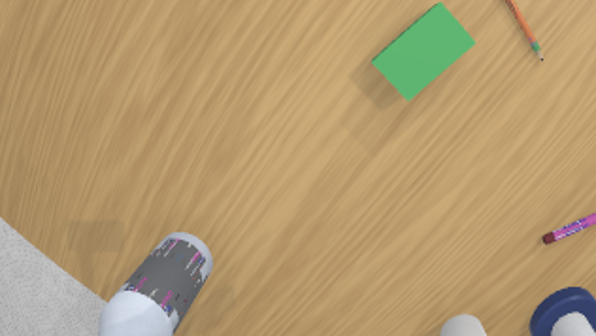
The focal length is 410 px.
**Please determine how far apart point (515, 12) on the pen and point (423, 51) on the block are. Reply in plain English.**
Roughly 9.6 centimetres.

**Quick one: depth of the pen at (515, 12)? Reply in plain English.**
Depth: 29.5 centimetres.

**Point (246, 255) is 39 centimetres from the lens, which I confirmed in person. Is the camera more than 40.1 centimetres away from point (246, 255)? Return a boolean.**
False

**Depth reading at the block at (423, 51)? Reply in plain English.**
Depth: 28 centimetres.

